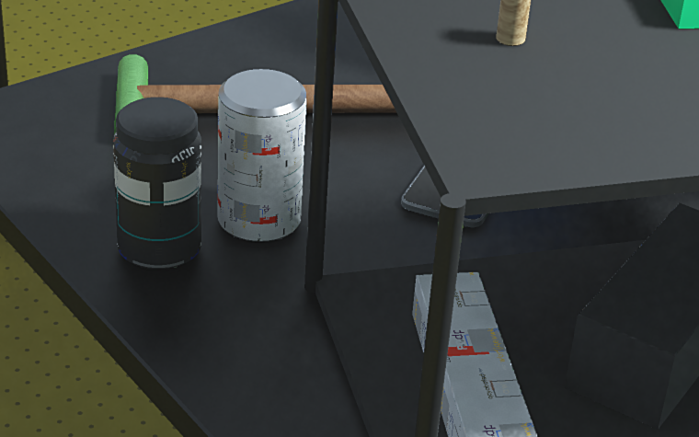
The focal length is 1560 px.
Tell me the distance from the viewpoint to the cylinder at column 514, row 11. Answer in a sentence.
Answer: The cylinder at column 514, row 11 has a depth from the camera of 0.934 m.
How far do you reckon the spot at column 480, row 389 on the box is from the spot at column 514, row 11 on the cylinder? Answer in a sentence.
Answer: The distance from the spot at column 480, row 389 on the box to the spot at column 514, row 11 on the cylinder is 0.249 m.
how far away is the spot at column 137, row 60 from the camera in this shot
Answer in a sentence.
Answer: In camera coordinates, the spot at column 137, row 60 has a depth of 1.386 m.
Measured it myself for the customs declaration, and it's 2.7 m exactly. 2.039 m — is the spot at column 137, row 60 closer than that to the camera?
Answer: No
